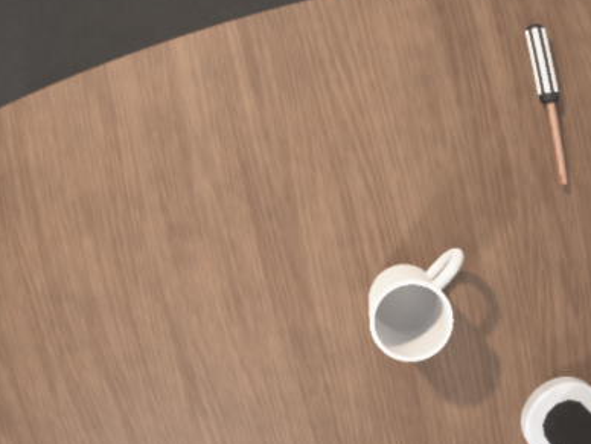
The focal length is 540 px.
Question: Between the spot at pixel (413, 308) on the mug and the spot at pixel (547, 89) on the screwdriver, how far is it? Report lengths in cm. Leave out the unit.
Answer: 24.9

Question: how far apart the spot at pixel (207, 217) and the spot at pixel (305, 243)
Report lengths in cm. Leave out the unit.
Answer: 10

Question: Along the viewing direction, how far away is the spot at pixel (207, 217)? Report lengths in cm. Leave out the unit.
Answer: 53

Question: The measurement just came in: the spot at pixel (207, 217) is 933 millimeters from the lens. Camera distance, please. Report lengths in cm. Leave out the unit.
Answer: 93.3

